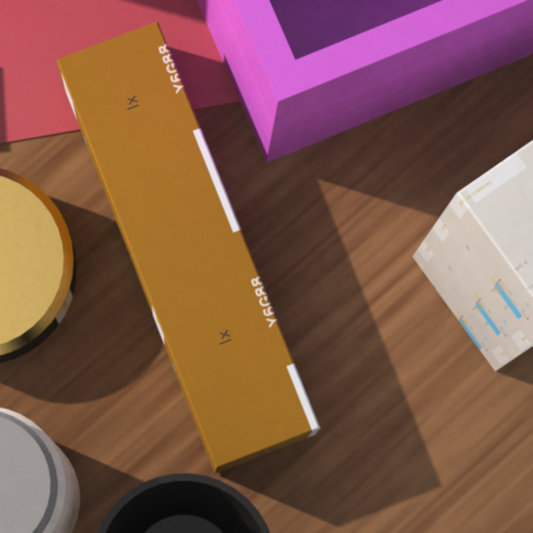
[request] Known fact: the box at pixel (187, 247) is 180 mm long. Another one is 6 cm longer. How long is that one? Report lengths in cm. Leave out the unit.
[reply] 24
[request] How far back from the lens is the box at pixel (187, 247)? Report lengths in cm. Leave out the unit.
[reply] 82.9
